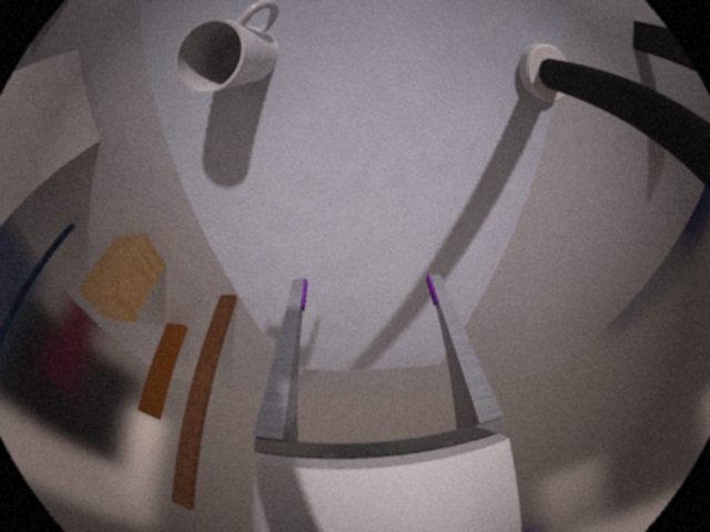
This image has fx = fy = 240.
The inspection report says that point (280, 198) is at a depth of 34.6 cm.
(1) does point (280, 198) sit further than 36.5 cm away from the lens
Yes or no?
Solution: no
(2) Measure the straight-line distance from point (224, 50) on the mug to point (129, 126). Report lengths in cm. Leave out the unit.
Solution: 113.8
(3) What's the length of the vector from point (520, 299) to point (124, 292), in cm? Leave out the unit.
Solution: 276.8
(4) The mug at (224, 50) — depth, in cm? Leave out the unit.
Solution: 17.7
